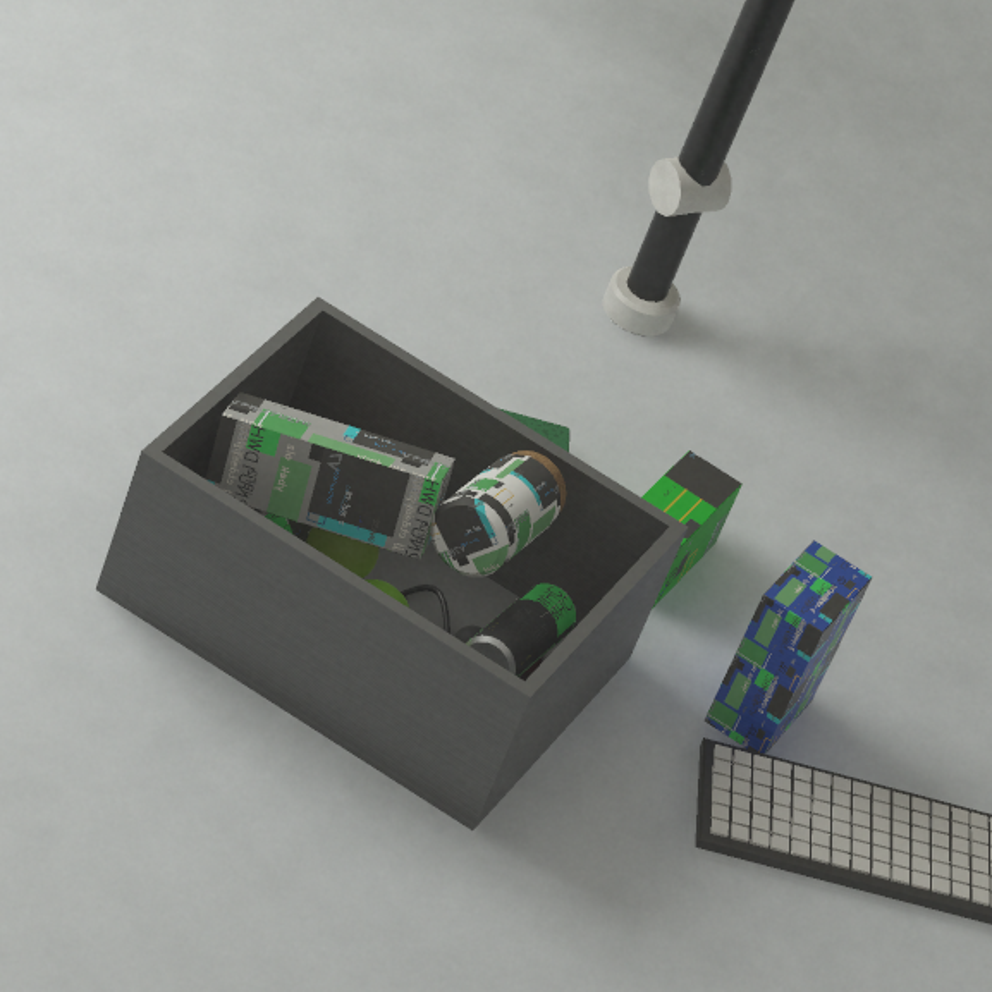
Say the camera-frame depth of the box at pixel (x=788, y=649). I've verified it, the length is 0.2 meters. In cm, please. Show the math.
Physical size ≈ 20.0 cm (as stated)
Edge pixels: (739, 743), (834, 554)
Size in pixels = √((834 - 739)² + (743 - 554)²) = 212 px
Focal length ≈ 4520 px
Depth = focal length · physical size / size in pixels = 4520 · 20.0 / 212 = 426.4 cm
